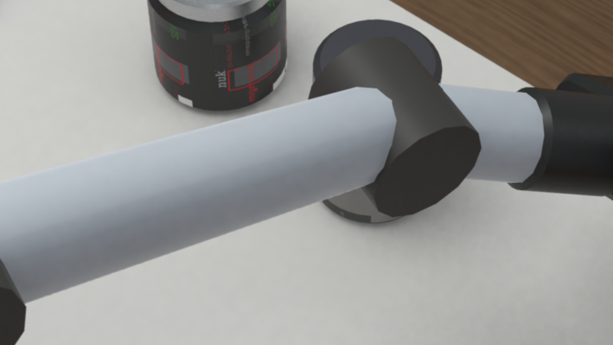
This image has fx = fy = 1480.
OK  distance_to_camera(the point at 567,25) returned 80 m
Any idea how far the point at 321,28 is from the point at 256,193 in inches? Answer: 16.7 inches
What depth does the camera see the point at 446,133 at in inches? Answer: 26.3 inches
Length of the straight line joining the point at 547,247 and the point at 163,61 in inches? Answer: 10.5 inches
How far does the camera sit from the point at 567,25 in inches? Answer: About 79.8 inches, going by the photo. Is 80 m a typo?
